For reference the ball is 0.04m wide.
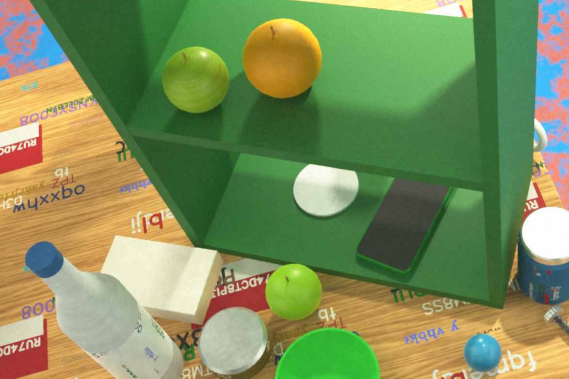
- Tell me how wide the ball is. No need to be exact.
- 0.04m
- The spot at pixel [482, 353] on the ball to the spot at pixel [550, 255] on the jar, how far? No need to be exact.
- 0.13m
